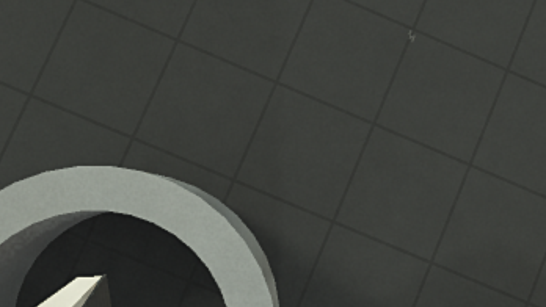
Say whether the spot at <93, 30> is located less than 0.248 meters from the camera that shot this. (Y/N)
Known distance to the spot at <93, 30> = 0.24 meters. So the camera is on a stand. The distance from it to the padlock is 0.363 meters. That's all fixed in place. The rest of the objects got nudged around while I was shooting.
Y
